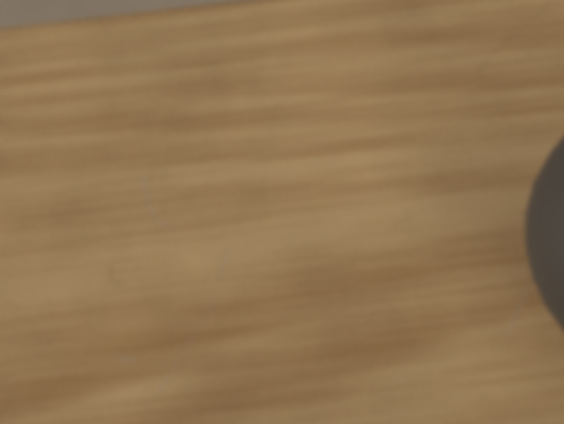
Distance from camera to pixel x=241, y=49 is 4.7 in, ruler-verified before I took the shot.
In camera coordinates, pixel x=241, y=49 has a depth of 4.7 in.
